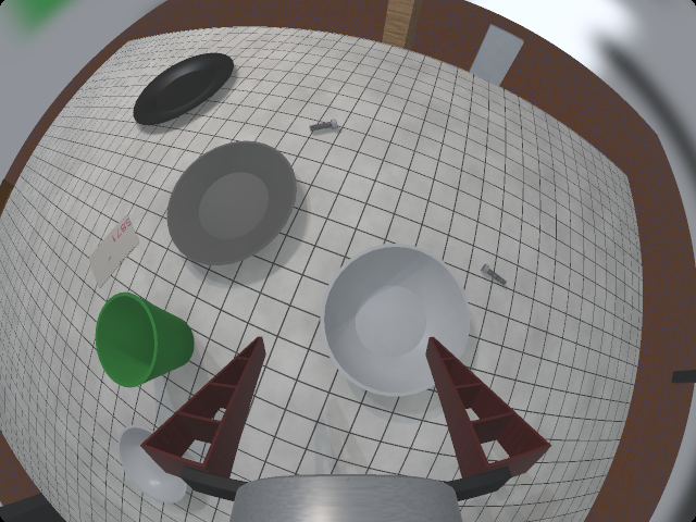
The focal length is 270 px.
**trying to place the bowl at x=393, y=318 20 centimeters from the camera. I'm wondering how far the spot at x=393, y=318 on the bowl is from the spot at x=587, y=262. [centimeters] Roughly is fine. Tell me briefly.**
Looks like 30 centimeters.

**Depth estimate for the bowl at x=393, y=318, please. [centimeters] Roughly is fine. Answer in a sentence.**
The depth is 24 centimeters.

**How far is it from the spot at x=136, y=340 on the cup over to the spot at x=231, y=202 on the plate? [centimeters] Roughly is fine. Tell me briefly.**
Around 17 centimeters.

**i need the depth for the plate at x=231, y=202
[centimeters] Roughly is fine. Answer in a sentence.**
It's roughly 26 centimeters from the lens.

